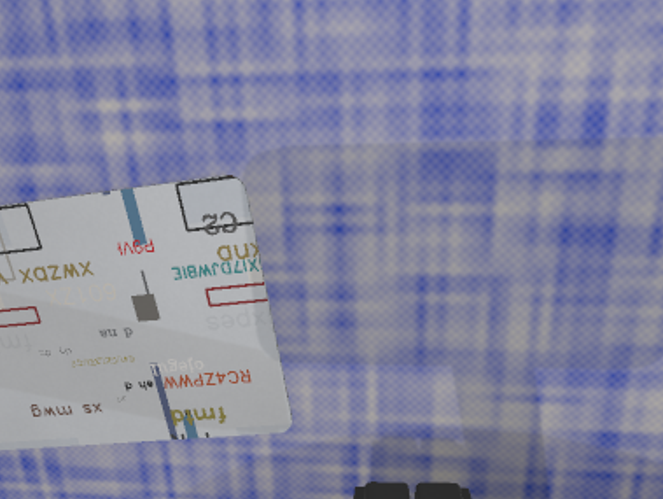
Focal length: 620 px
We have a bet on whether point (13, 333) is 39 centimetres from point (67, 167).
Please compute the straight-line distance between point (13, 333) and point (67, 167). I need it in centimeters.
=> 3.8 centimetres
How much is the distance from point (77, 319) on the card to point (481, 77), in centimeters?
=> 8.9 centimetres
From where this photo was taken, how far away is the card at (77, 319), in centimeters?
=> 12.4 centimetres
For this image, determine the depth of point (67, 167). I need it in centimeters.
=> 11.5 centimetres
